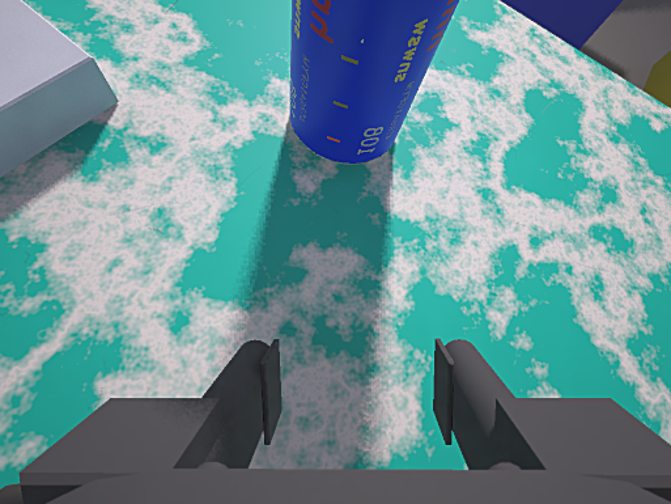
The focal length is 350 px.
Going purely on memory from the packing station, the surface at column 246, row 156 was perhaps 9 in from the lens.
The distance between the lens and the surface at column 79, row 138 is 6 in.
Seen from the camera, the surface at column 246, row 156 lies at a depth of 6 in.
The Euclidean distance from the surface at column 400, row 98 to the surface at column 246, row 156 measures 3 in.
